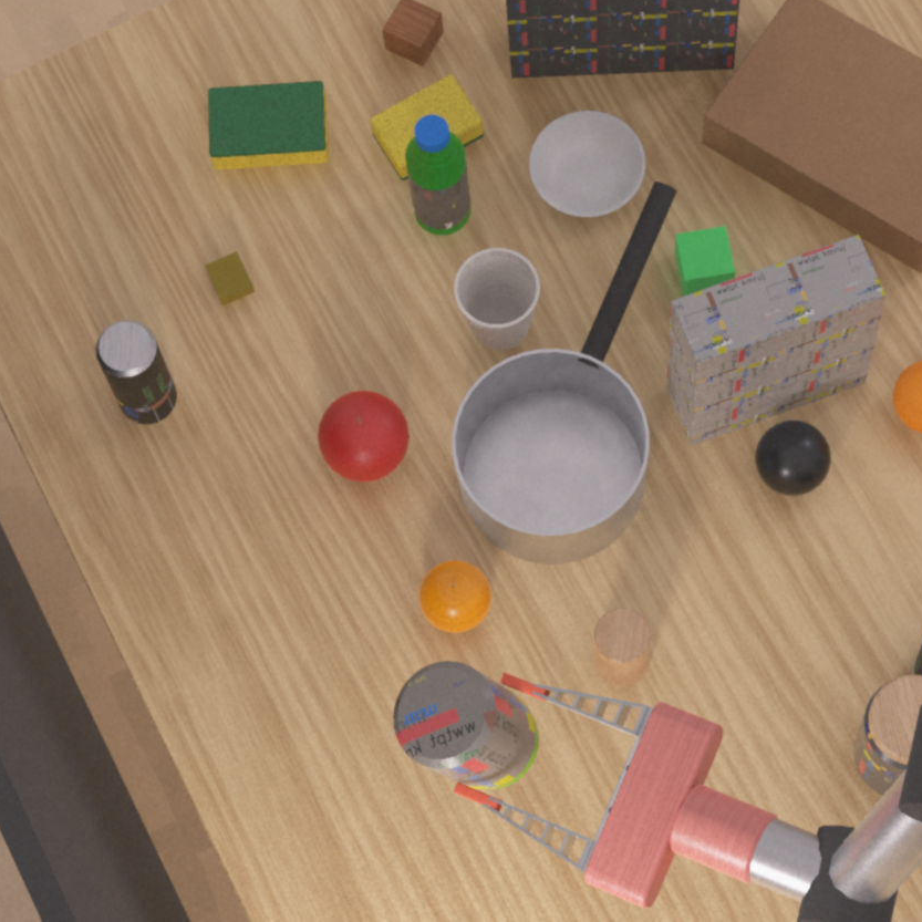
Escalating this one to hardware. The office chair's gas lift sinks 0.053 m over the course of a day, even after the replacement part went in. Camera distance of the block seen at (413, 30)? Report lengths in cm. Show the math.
True size ~ 4.9 cm
Endpoints: (388, 18), (436, 42)
Apparent size = sqrt((436 - 388)**2 + (42 - 18)**2) = 54 px
Focal length ~ 2920 px
Depth = focal length * true size / apparent size = 2920 * 4.9 / 54 = 265.0 cm
